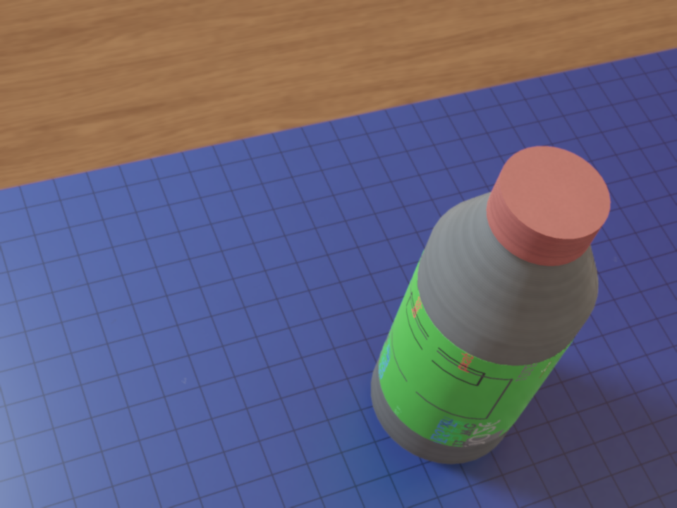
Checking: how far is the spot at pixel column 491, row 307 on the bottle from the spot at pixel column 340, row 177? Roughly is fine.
The vector from the spot at pixel column 491, row 307 on the bottle to the spot at pixel column 340, row 177 has a length of 15 cm.

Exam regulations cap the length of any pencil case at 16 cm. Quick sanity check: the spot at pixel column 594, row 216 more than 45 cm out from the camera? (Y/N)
N

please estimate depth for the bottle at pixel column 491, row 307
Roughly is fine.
In camera coordinates, the bottle at pixel column 491, row 307 has a depth of 31 cm.

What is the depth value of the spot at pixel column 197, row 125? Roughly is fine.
In camera coordinates, the spot at pixel column 197, row 125 has a depth of 149 cm.

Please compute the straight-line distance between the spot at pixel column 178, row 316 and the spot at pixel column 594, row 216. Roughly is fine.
Measured in 3D, the distance from the spot at pixel column 178, row 316 to the spot at pixel column 594, row 216 is 16 cm.

